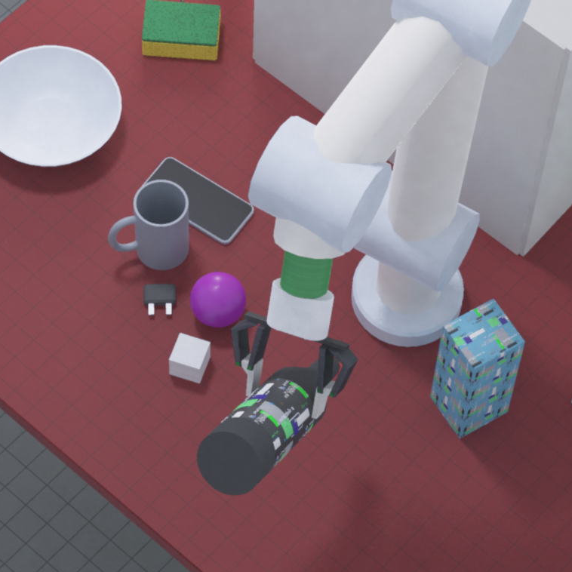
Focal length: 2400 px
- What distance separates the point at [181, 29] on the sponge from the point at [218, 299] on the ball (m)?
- ~0.43 meters
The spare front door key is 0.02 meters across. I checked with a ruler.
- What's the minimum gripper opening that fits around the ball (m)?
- ~0.07 meters
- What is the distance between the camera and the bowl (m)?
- ~3.18 meters
